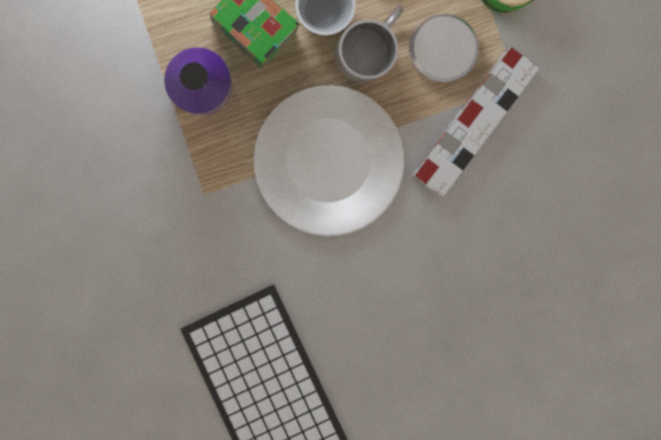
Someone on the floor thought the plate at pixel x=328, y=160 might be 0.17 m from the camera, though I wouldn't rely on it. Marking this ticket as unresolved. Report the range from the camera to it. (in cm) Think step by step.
True span ≈ 18.5 cm
Endpoints: (254, 160), (403, 160)
Span in the image = 403 − 254 = 149 px
Focal length ≈ 1580 px
Distance = focal length × true span / span in the image = 1580 × 18.5 / 149 = 196.2 cm
